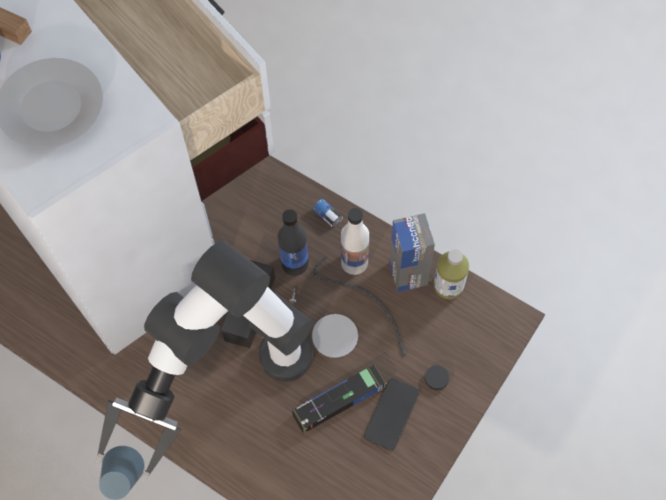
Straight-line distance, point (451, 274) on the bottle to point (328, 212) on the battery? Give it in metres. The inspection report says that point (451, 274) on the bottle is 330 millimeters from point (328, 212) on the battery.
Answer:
0.33 metres
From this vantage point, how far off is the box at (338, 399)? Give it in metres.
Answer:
2.09 metres
